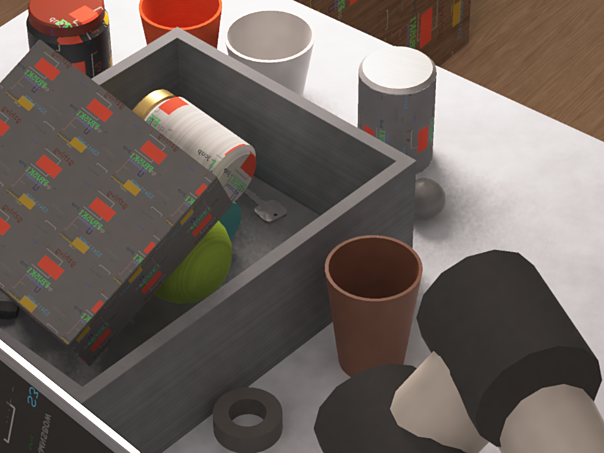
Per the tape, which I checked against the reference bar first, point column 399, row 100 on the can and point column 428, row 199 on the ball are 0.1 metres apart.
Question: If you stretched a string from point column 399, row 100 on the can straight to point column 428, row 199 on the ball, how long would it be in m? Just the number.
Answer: 0.1

